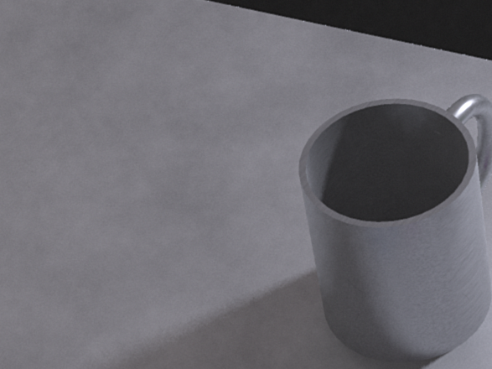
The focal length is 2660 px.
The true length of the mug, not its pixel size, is 4.4 in.
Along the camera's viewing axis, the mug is 43.2 in out.
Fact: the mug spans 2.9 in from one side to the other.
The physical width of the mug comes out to 2.9 in.
